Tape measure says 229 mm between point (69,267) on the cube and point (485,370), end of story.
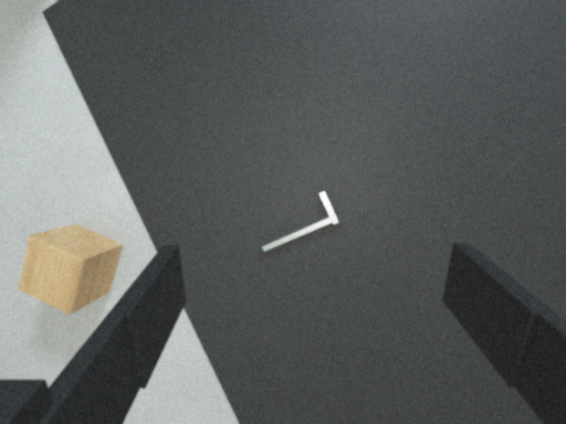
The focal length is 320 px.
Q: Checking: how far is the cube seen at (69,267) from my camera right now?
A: 169 mm from the camera.
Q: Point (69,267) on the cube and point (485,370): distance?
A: I'll go with the given 229 mm.
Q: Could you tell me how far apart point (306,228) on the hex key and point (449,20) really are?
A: 120 mm
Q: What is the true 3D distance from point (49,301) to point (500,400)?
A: Straight line: 251 mm.
